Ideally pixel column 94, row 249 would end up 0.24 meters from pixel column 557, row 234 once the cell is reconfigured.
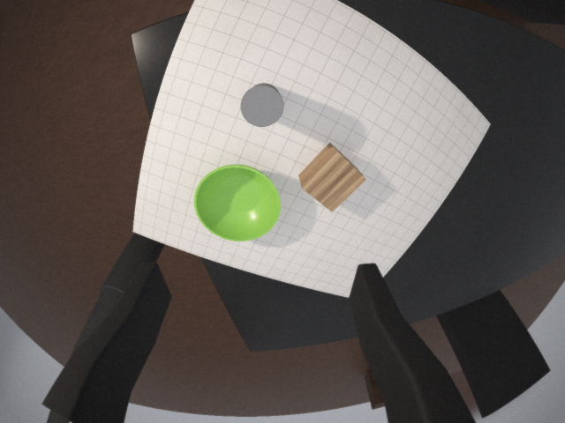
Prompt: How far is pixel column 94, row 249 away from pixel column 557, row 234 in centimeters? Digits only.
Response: 216.4

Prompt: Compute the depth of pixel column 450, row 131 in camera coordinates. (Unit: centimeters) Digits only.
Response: 29.3

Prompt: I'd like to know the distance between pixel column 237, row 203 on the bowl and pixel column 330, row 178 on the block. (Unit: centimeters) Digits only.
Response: 13.1

